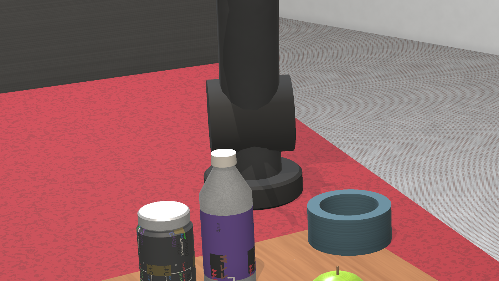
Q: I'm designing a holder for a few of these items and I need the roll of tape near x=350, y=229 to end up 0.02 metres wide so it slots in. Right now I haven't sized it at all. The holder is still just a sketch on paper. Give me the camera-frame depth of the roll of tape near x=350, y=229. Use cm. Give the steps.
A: Actual size: about 10.6 cm
Edges: (307, 223), (391, 221)
Apparent size = sqrt((391 - 307)^2 + (223 - 221)^2) = 84 px
Focal length: about 1300 px
Distance = focal length * actual size / apparent size = 1300 * 10.6 / 84 = 164.0 cm
